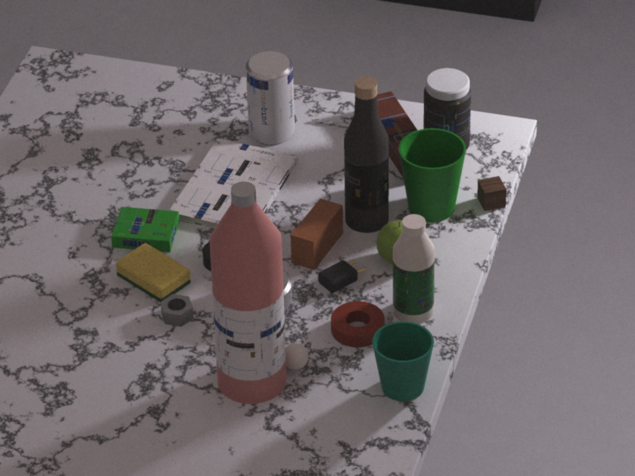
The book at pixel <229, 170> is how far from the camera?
3.62 m.
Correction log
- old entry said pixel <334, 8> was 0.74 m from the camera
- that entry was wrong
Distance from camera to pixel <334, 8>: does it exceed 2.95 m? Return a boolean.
True
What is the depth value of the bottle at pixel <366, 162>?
3.45 m.
